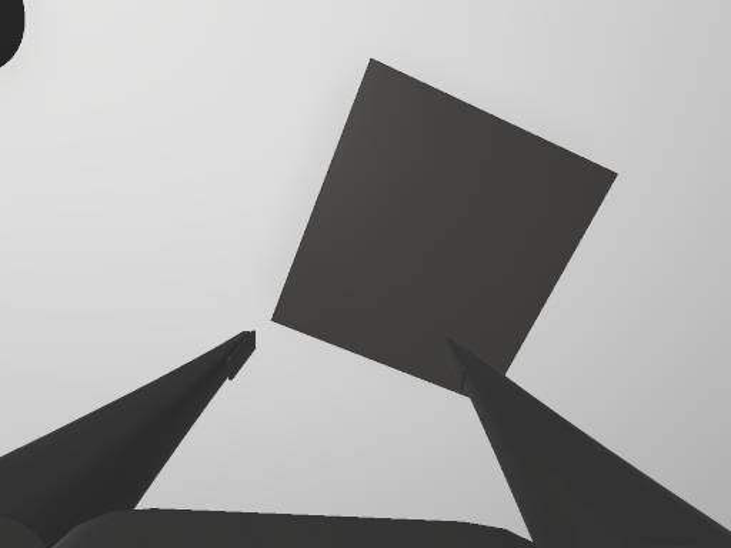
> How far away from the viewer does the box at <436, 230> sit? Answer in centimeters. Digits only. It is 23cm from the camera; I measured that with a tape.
23
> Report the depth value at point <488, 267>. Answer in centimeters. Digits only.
23.6
